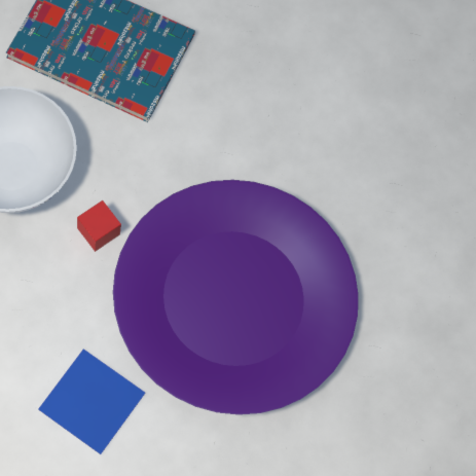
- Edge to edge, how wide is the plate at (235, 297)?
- 26.7 cm
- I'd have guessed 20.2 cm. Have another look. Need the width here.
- 26.7 cm
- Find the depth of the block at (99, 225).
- 119.3 cm
